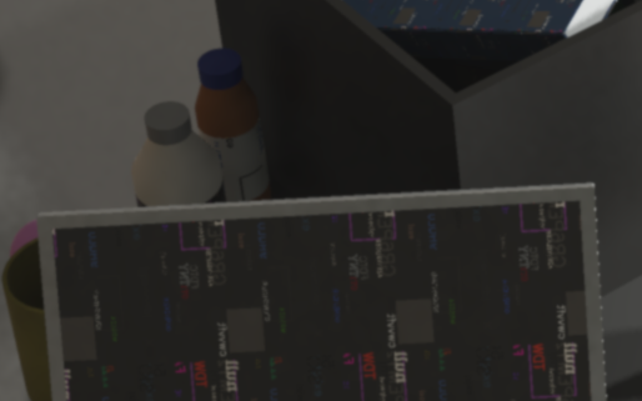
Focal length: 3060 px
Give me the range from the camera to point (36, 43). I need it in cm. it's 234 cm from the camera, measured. 234 cm
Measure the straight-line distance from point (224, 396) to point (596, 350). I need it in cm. 23 cm
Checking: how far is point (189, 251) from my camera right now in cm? 188 cm
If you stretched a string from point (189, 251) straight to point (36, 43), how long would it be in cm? 51 cm
